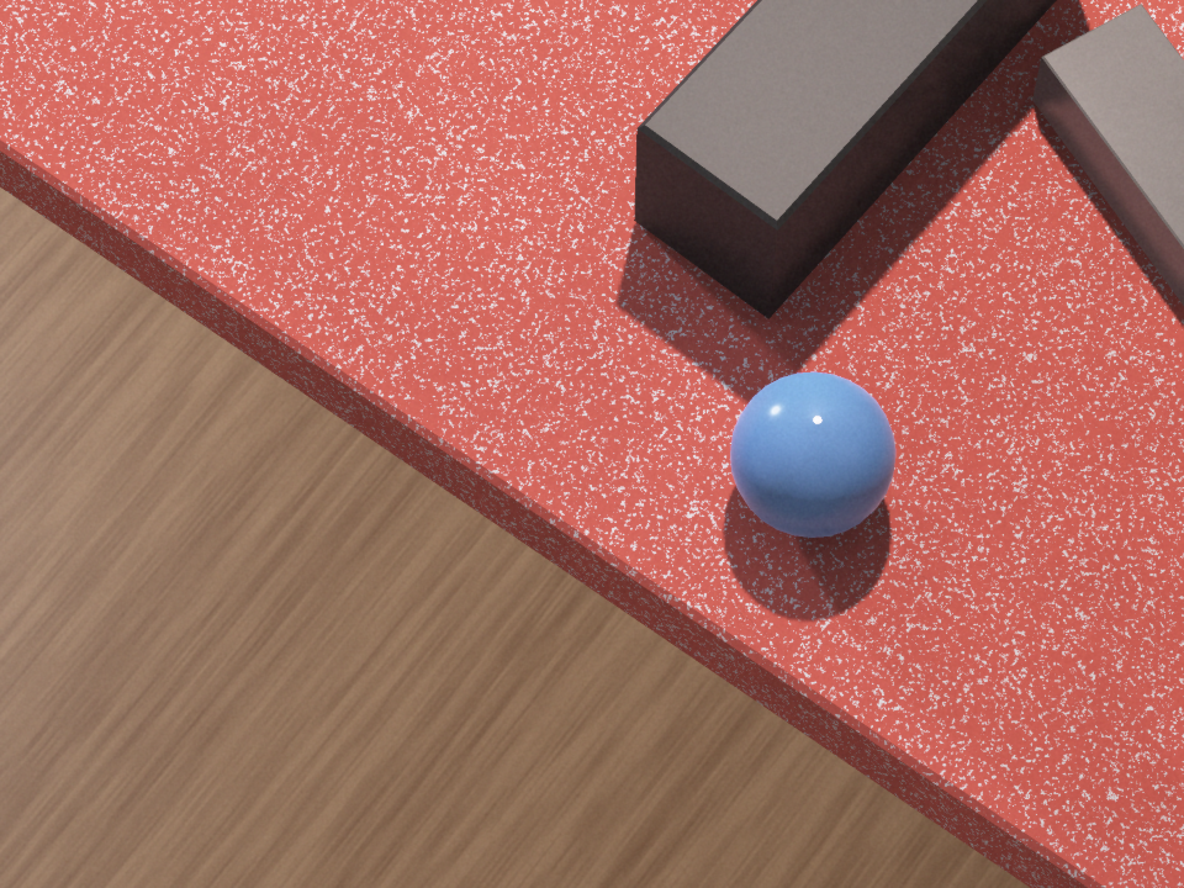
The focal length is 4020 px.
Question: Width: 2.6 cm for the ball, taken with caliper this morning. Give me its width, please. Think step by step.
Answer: Physical size ≈ 2.6 cm (your figure)
Answer: 2.6 cm
